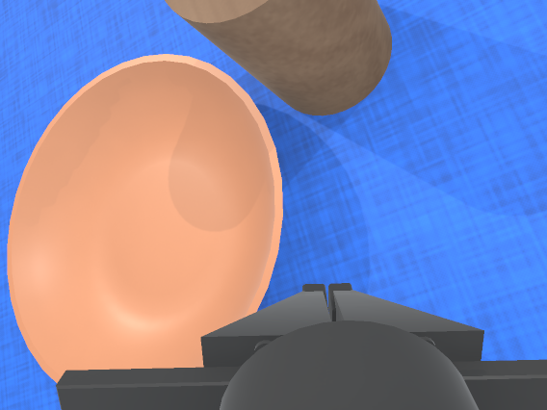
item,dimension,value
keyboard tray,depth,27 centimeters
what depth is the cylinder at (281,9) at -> 12.2 centimeters
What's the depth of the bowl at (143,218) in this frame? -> 21.5 centimeters
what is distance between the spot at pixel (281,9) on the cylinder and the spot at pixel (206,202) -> 9.8 centimeters
